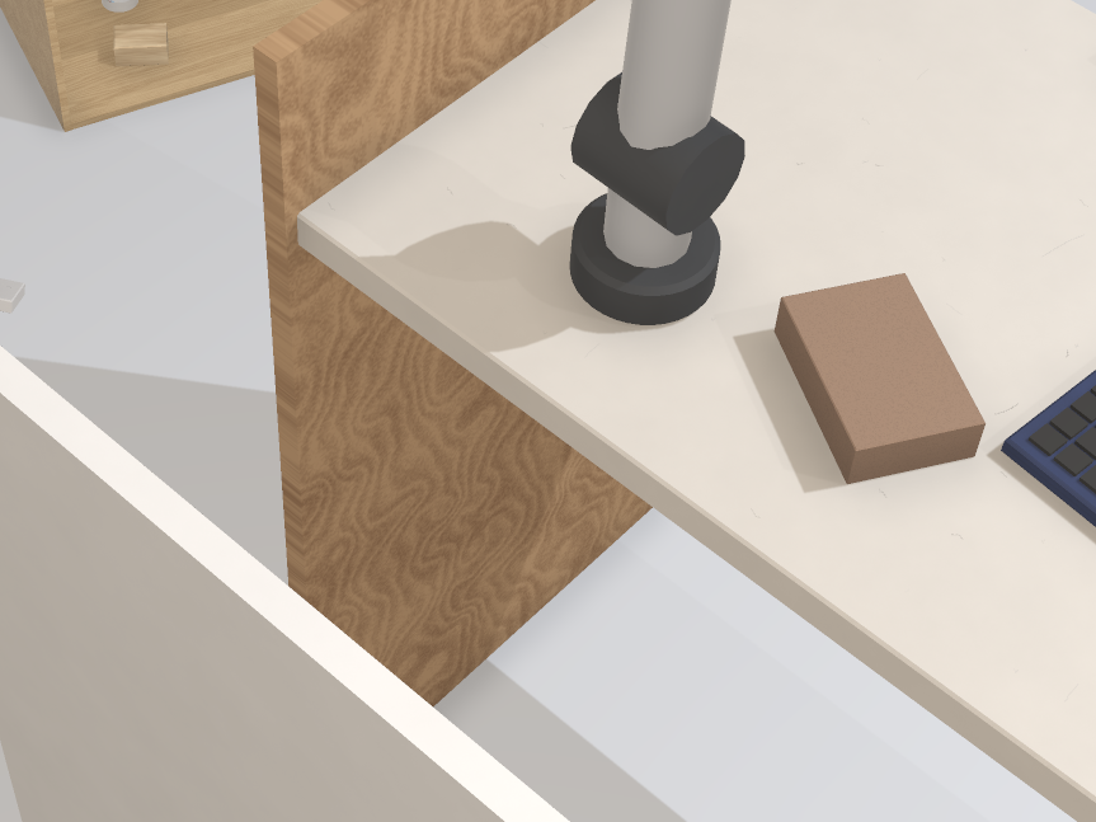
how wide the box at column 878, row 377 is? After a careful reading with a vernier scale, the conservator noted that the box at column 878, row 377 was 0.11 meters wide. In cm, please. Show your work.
True size = 11.0 cm, as given
So the width is 11.0 cm.
